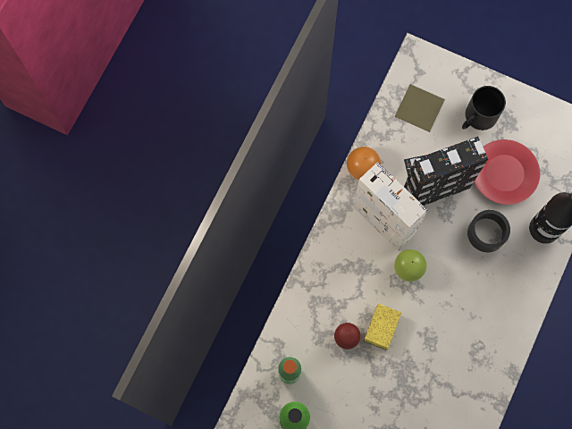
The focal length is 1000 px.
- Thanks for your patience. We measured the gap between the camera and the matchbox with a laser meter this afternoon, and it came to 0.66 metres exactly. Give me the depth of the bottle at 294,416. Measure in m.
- about 2.13 metres
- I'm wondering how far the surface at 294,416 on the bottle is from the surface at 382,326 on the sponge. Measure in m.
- about 0.34 metres
